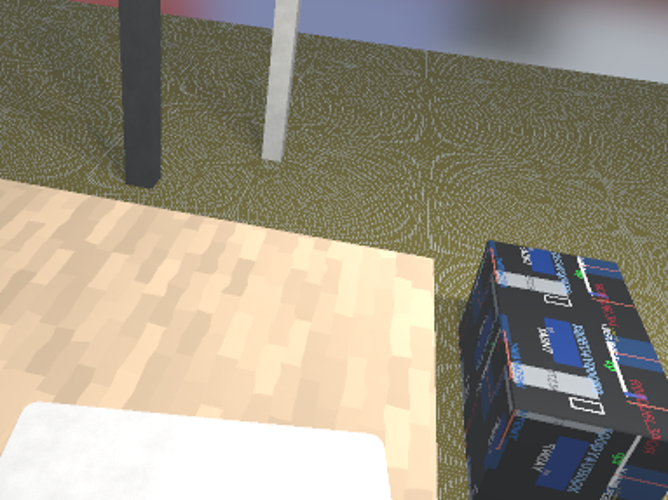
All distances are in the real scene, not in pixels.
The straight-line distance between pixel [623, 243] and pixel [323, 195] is 116.5 cm.
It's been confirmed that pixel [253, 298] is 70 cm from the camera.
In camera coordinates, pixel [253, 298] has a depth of 70 cm.
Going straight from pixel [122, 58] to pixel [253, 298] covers 180.9 cm.
